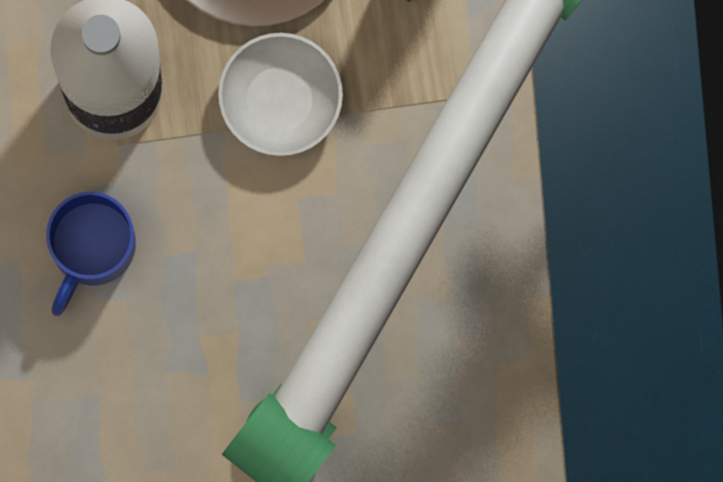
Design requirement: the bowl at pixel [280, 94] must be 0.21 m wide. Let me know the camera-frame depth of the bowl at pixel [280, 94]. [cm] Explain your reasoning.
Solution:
True span ≈ 10.9 cm
Edges: (225, 66), (335, 121)
Span in the image = √((335 - 225)² + (121 - 66)²) = 123 px
Focal length ≈ 2840 px
Distance from the camera = focal length × true span / span in the image = 2840 × 10.9 / 123 = 251.7 cm
